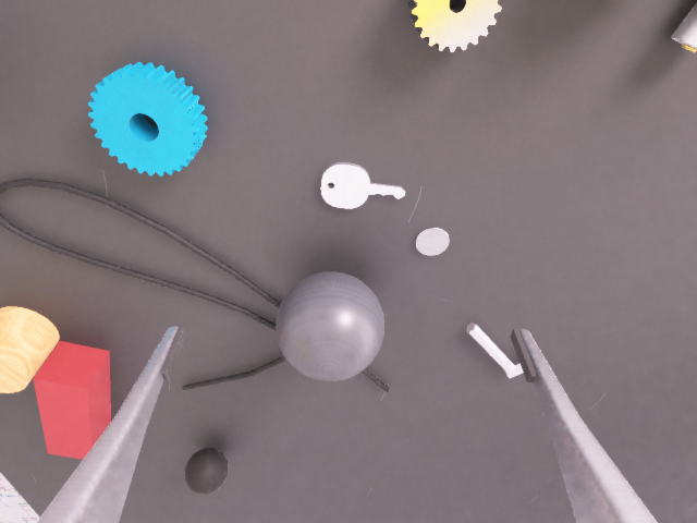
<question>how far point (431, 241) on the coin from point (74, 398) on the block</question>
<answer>11 inches</answer>
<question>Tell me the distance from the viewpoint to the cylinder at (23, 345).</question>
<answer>11.6 inches</answer>
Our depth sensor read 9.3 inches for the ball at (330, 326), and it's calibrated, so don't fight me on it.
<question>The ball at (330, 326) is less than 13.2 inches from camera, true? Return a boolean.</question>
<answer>true</answer>
